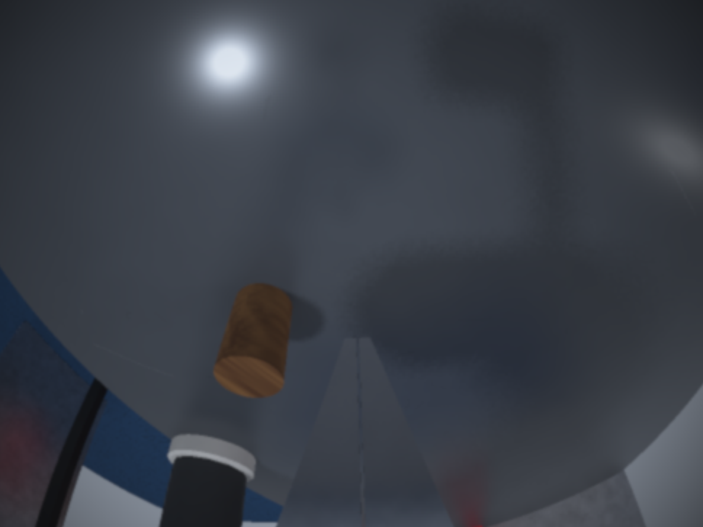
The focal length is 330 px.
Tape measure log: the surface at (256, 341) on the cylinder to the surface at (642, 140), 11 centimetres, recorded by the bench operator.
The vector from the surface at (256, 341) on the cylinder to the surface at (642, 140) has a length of 11 centimetres.
